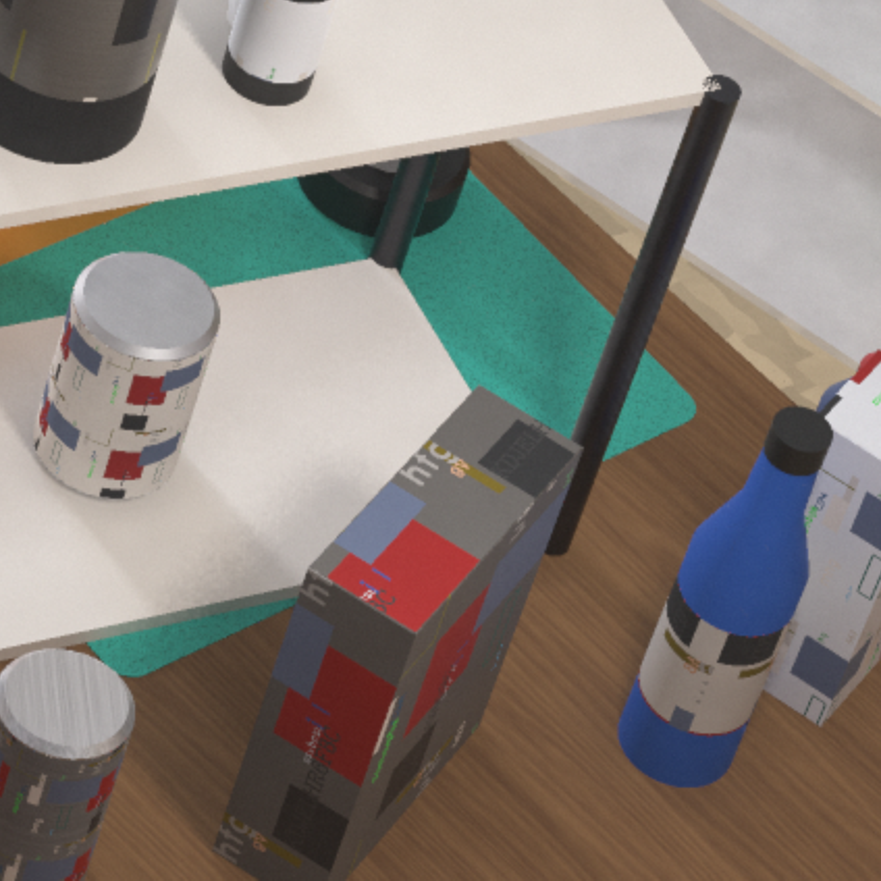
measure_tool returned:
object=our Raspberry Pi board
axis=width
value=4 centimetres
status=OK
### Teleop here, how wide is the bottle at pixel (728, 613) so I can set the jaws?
6 centimetres

